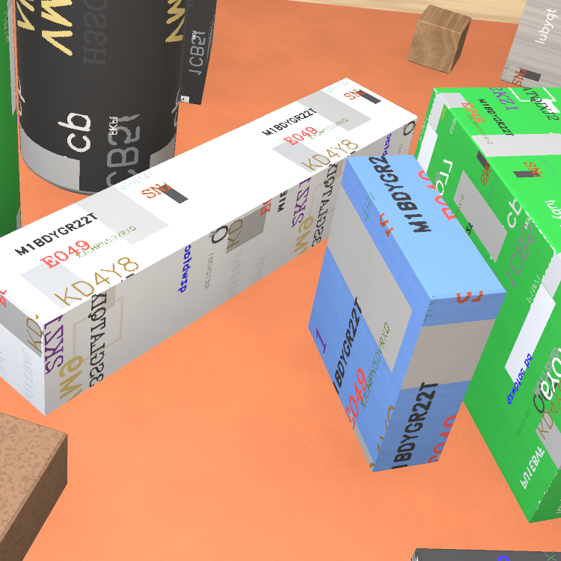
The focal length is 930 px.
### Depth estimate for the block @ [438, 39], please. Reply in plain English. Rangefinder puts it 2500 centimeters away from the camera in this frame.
That 2500 centimeters doesn't fit this picture. I'd estimate 51.9 centimeters.

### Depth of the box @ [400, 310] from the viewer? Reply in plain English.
The camera is 27.2 centimeters from the box @ [400, 310].

